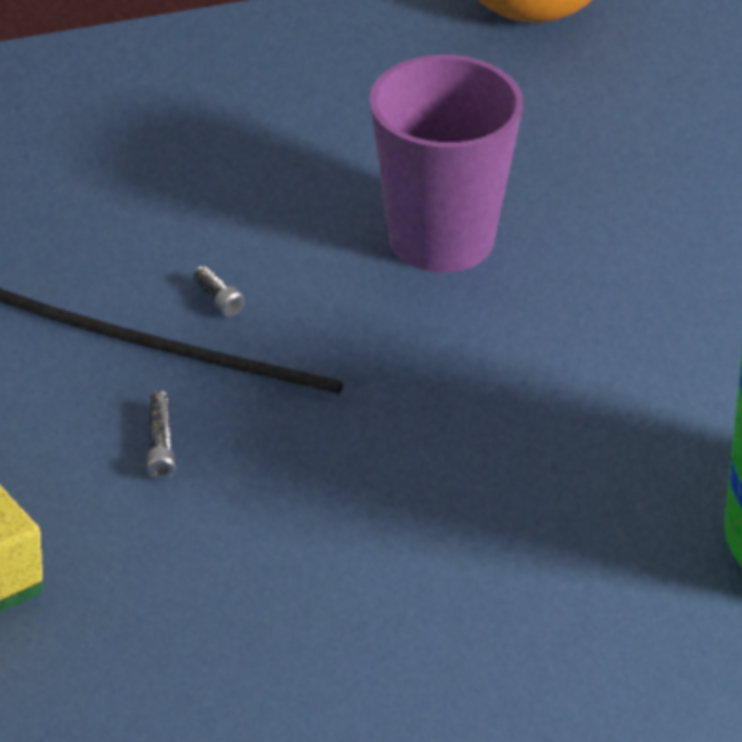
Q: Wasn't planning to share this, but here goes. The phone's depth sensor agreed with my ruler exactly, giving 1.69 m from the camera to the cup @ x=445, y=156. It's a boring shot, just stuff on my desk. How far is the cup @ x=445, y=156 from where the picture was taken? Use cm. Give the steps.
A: Distance from the camera ≈ 169.0 cm (from the question)
So the depth is 169.0 cm.
